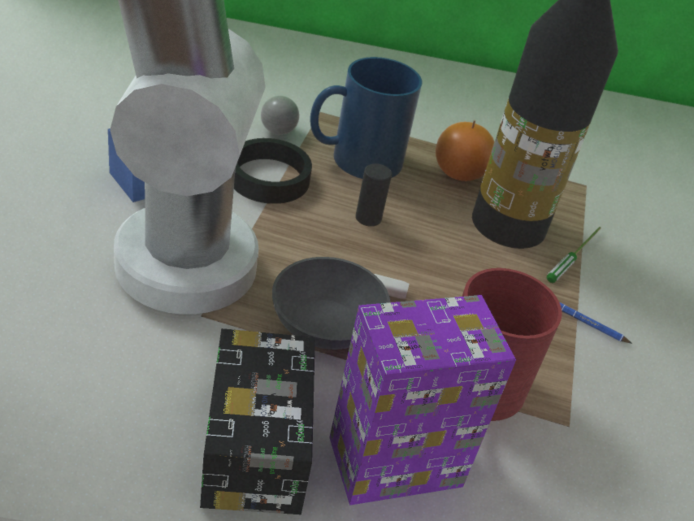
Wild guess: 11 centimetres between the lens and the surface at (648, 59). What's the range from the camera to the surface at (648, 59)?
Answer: 123.7 centimetres
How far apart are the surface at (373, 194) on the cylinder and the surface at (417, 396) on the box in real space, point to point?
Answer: 35.4 centimetres
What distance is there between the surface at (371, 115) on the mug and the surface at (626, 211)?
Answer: 34.4 centimetres
